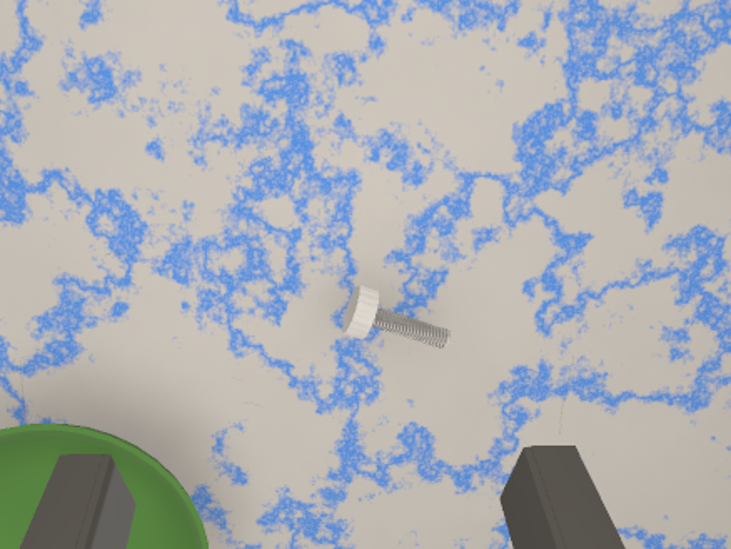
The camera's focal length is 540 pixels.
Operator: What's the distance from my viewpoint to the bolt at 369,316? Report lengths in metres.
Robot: 0.242 m
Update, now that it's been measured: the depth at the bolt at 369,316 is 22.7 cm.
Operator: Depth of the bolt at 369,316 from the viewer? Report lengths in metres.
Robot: 0.227 m
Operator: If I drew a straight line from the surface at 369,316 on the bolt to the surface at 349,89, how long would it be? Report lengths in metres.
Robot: 0.094 m
